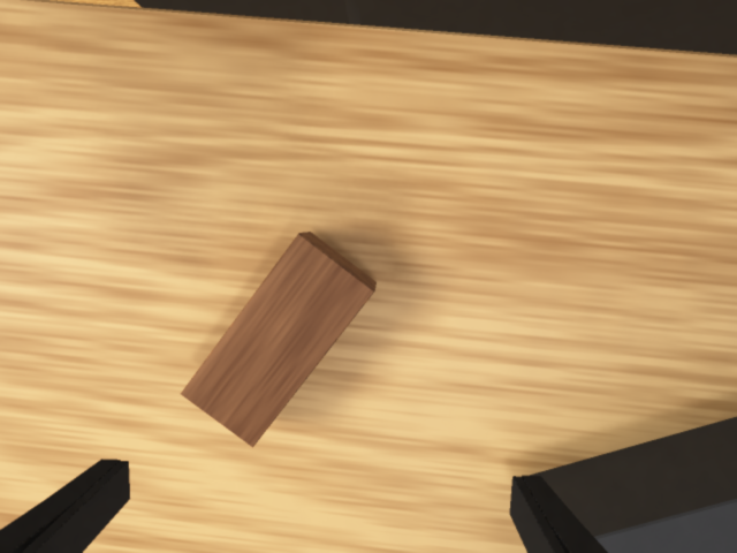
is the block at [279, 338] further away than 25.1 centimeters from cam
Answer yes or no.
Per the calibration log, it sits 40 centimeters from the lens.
yes
